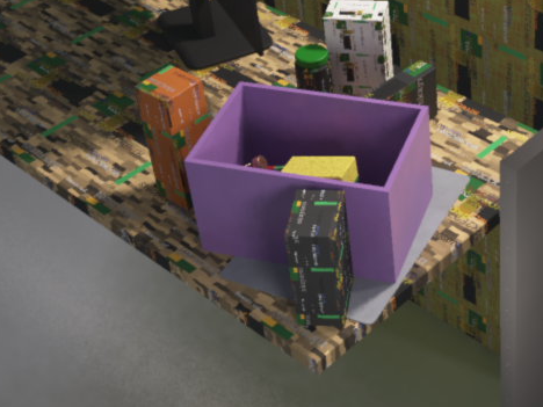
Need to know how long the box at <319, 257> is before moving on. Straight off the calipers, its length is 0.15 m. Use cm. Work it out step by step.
Physical size ≈ 15.0 cm (as stated)
There's nothing to calculate: the length is 15.0 cm.
